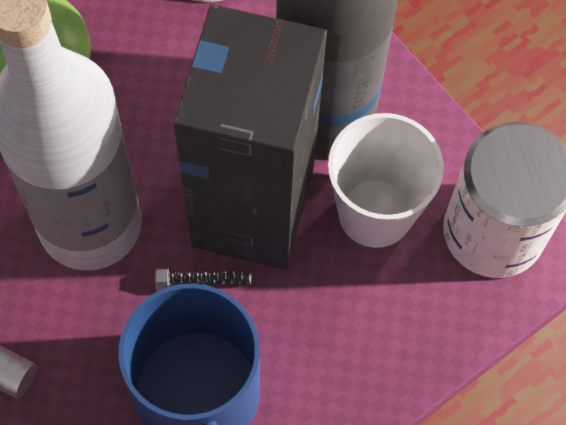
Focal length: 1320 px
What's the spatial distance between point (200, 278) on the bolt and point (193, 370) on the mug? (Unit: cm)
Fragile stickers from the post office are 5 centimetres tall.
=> Around 6.6 cm.
